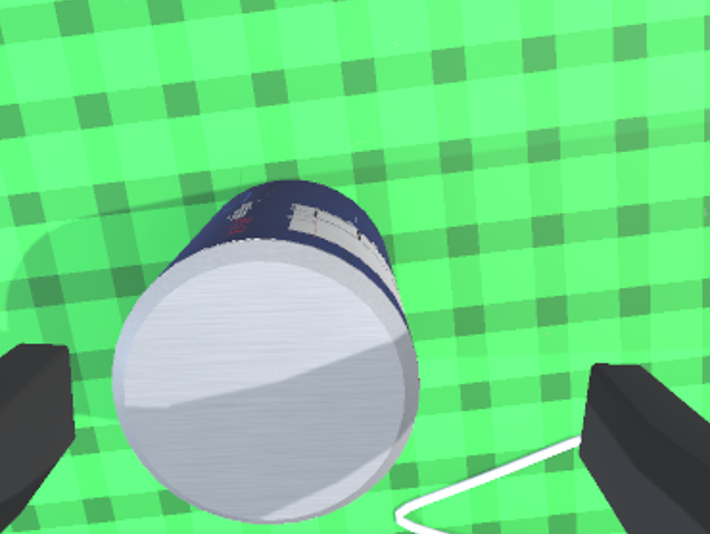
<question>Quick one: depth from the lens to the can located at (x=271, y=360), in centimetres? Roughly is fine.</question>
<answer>16</answer>
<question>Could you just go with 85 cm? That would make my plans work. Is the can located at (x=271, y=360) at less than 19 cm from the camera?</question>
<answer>yes</answer>
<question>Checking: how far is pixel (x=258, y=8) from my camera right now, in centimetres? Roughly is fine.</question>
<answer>25</answer>
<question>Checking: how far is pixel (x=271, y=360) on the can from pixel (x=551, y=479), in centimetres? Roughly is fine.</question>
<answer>18</answer>
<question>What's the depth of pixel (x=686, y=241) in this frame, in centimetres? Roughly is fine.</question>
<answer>27</answer>
